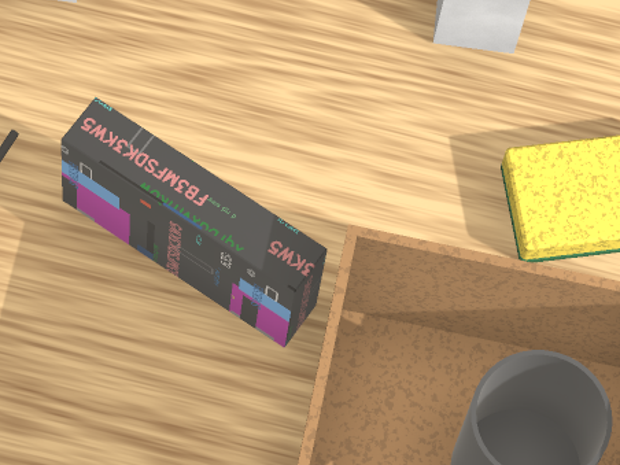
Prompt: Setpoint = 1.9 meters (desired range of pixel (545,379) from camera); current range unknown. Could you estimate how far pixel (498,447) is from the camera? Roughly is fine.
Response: 1.7 meters

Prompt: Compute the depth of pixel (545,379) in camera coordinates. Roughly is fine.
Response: 1.7 meters

